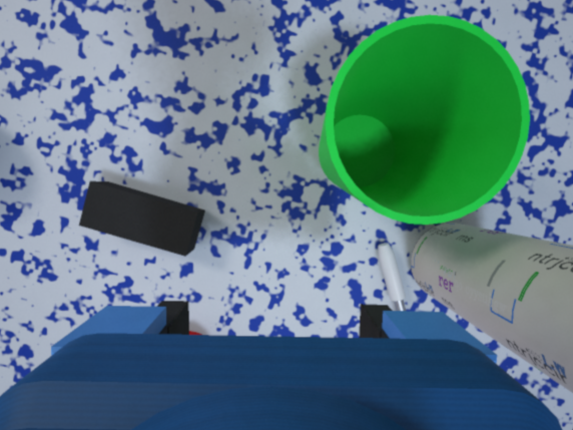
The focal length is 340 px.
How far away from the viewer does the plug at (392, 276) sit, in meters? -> 0.226 metres
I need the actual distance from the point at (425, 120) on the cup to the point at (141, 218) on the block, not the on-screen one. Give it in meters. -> 0.173 metres
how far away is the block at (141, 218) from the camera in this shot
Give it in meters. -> 0.202 metres
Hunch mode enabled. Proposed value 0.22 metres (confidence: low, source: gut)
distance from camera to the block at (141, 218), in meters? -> 0.202 metres
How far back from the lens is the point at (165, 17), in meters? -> 0.216 metres
